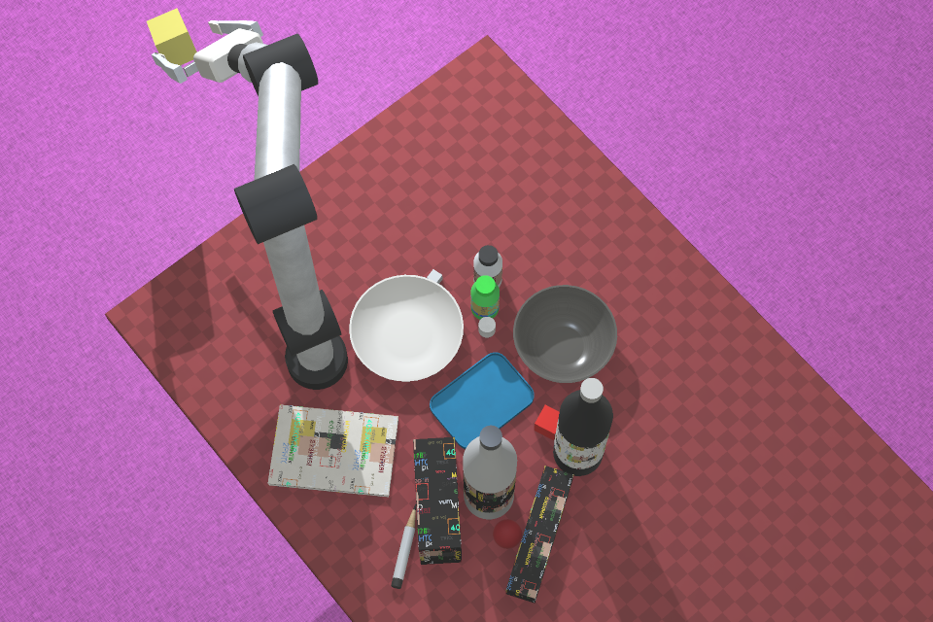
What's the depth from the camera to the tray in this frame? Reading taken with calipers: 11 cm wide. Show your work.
Real size = 11.0 cm, as given
Opposite edges: (445, 428), (518, 372)
Apparent size = √((518 − 445)² + (428 − 372)²) = 92 px
Focal length ≈ 1570 px
Distance from the camera = focal length × real size ÷ apparent size = 1570 × 11.0 ÷ 92 = 187.7 cm
